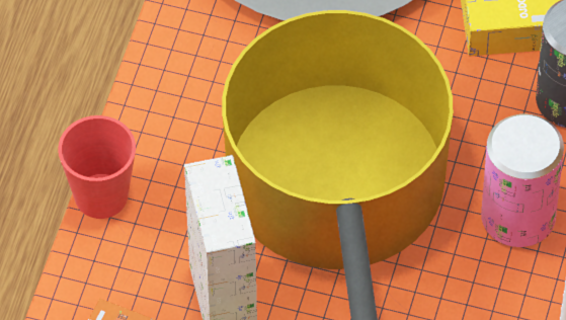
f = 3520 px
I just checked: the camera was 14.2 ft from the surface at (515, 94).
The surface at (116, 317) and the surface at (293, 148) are 1.1 ft apart.
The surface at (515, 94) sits 14.2 ft from the camera.
